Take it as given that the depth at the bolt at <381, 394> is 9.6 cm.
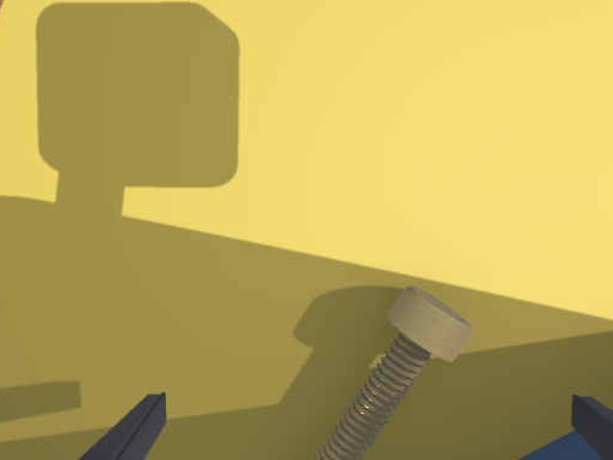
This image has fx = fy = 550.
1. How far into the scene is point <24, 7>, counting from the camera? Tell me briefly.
Depth: 9.9 cm.
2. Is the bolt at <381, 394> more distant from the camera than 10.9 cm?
no
